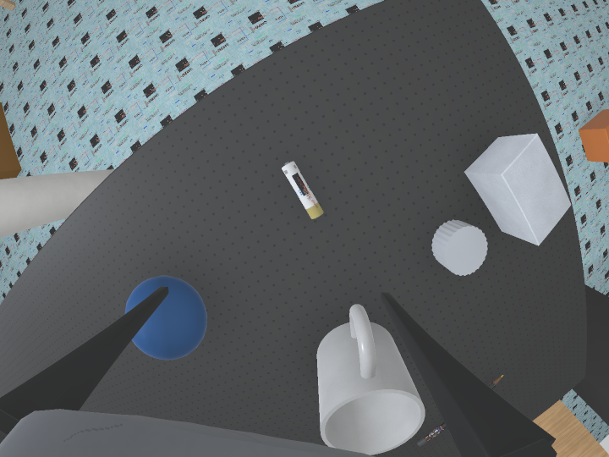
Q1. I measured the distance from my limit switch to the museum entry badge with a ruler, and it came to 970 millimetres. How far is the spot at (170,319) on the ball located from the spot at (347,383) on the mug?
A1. 124 millimetres

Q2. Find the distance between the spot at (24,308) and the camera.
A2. 251 millimetres

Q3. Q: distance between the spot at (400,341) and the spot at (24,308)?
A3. 446 millimetres

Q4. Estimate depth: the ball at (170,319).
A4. 181 millimetres

